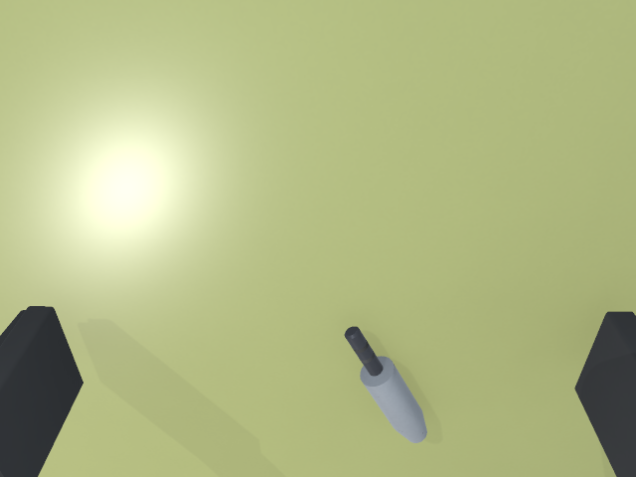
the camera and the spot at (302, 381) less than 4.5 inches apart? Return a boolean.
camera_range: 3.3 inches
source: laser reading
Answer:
True
